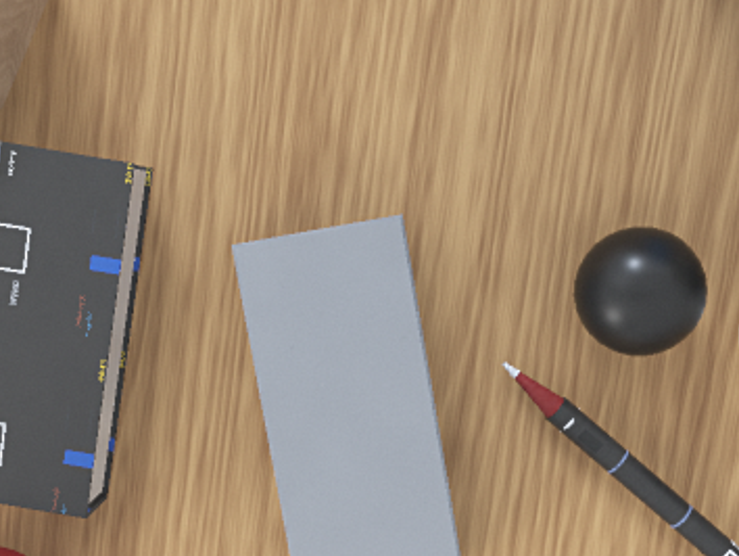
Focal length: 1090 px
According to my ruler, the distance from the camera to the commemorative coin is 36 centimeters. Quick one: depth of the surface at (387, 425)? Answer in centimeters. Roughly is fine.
roughly 35 centimeters
